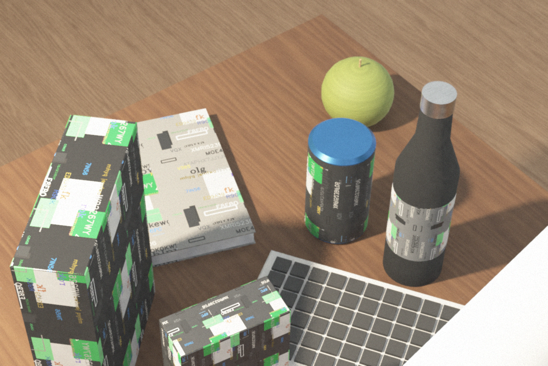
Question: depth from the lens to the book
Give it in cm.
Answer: 116.1cm

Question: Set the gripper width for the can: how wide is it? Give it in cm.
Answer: 6.5cm

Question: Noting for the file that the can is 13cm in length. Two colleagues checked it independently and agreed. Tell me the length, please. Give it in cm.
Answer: 13cm

